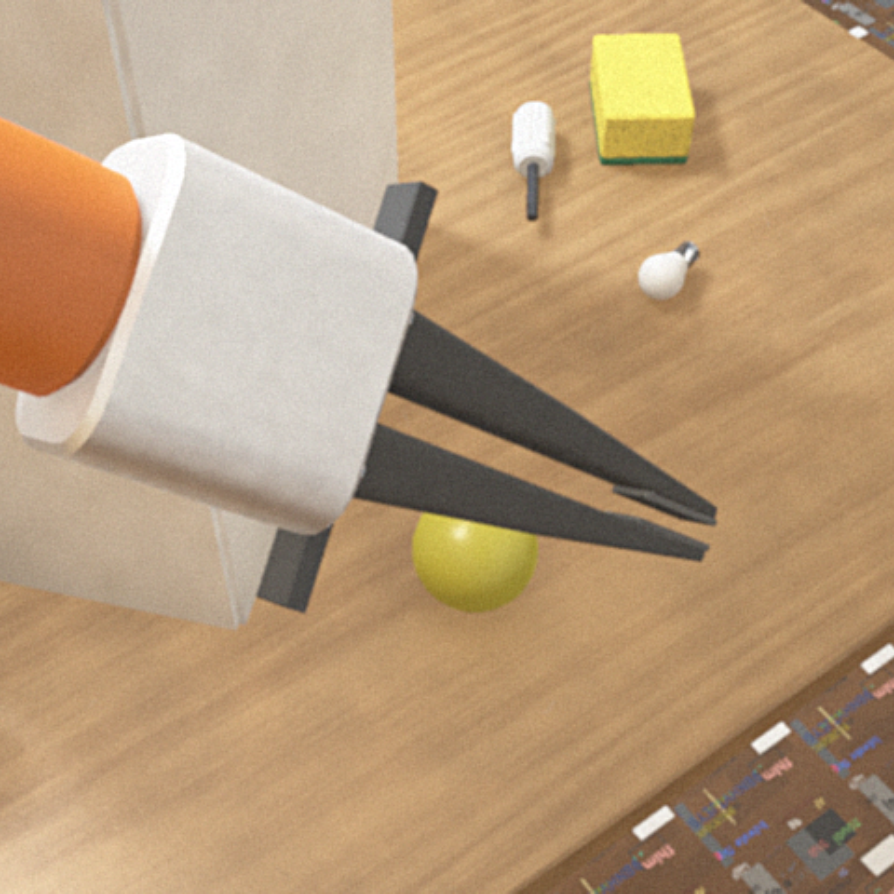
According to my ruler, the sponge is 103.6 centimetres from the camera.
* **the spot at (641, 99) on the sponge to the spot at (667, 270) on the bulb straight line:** 16 centimetres
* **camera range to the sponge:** 103.6 centimetres
